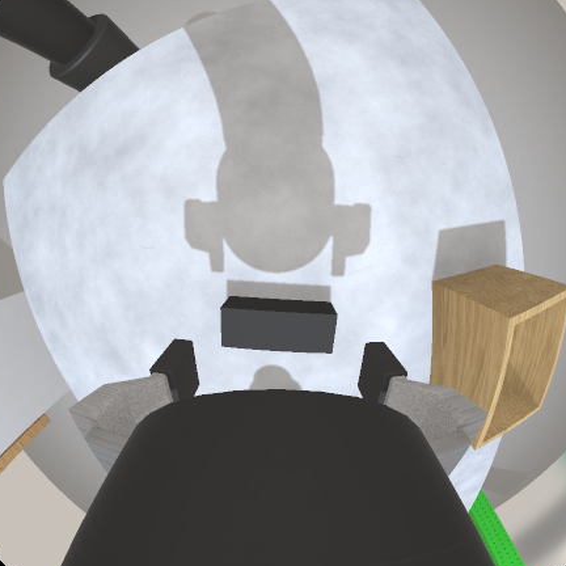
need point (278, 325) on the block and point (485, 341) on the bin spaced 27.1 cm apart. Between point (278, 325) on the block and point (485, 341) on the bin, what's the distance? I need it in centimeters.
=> Just about 13.3 cm.
